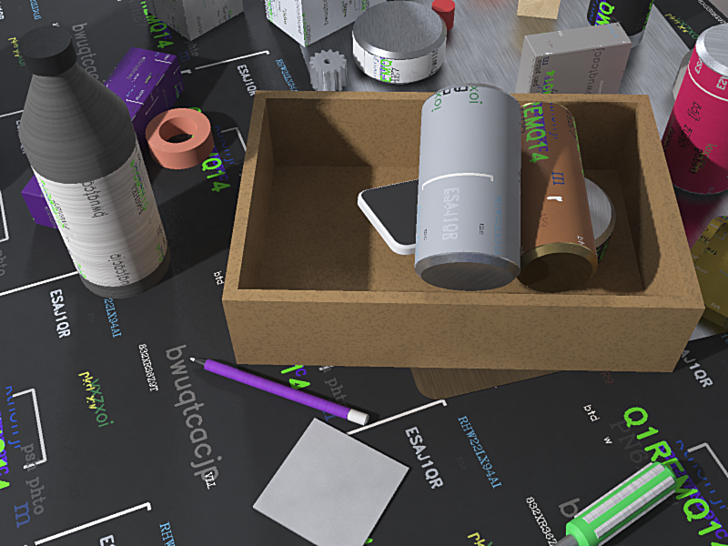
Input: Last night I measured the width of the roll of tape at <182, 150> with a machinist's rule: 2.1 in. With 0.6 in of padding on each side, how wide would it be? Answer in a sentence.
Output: It works out to 3.3 in.
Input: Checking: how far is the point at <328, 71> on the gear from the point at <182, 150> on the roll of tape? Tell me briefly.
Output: 6 in
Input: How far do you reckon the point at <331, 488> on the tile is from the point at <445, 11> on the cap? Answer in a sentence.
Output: It comes to 19 in.
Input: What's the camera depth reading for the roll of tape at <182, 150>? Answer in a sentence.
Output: That's 28 in.
